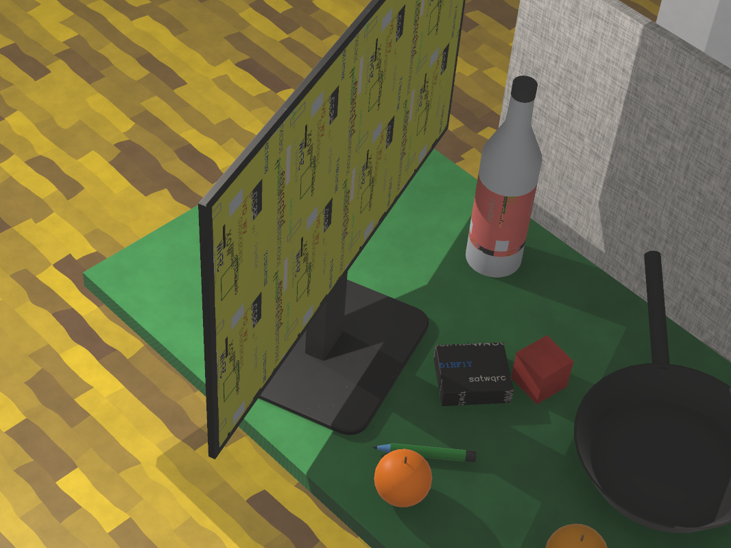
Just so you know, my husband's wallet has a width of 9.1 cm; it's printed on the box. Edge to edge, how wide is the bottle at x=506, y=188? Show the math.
Distance ≈ 174.9 cm
Edges: (478, 170), (537, 182)
Size in pixels = √((537 - 478)² + (182 - 170)²) = 60 px
Focal length ≈ 1400 px
Actual size = distance × size in pixels / focal length = 174.9 × 60 / 1400 = 7.5 cm
